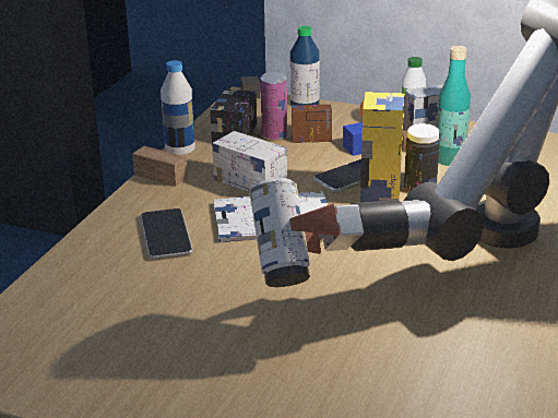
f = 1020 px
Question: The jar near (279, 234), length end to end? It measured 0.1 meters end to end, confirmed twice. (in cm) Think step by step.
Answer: Real span ≈ 10.0 cm (given)
Answer: 10.0 cm
